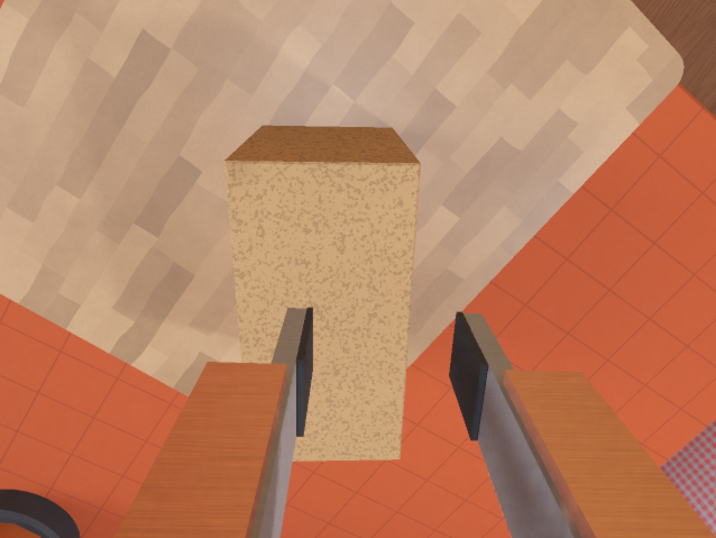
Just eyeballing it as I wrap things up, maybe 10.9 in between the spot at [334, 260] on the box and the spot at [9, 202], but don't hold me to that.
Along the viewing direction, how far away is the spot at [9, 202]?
Maybe 10.9 in.
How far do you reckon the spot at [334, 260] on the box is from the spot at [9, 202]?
That's roughly 8.2 in.
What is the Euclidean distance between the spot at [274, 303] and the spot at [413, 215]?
They're about 2.6 in apart.
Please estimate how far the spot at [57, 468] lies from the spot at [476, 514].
About 12.4 in, straight-line.
